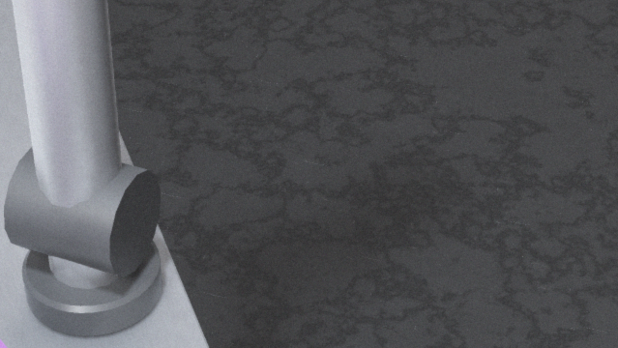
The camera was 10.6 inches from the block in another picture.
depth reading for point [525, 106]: 110.5 inches
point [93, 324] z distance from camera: 45.2 inches
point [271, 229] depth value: 99.3 inches
